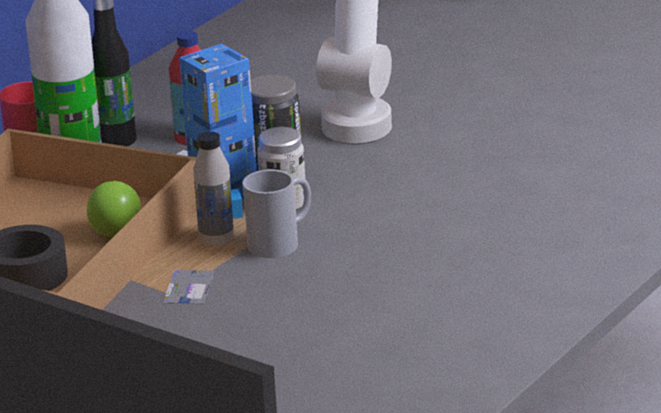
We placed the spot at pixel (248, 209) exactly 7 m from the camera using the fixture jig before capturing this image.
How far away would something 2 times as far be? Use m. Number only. 14
